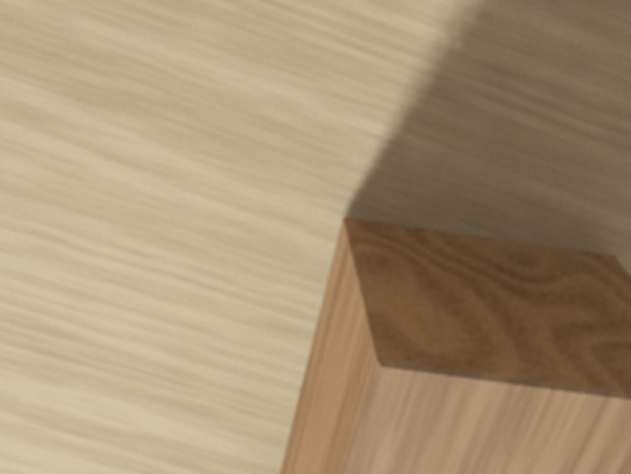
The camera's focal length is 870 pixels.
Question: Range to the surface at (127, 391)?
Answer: 184 mm

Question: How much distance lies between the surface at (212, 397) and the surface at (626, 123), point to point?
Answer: 97 mm

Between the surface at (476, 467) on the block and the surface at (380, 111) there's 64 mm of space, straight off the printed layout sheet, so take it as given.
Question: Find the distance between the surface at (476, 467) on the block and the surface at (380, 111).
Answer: 64 mm

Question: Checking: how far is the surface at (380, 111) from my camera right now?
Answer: 159 mm

